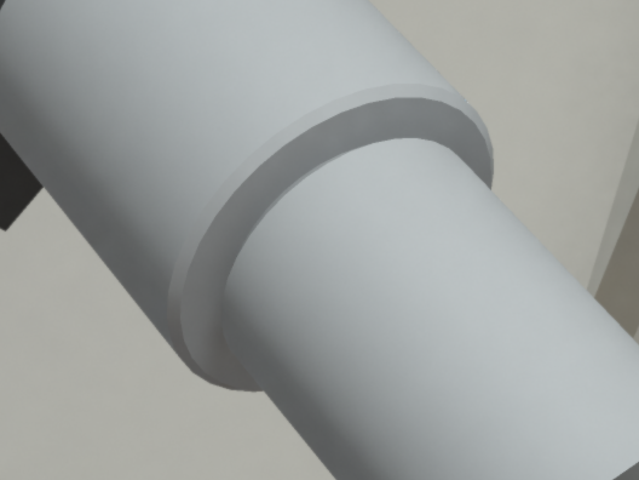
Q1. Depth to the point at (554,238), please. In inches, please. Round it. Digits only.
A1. 31

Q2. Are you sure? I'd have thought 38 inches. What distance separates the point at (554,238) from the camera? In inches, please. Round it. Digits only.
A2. 31

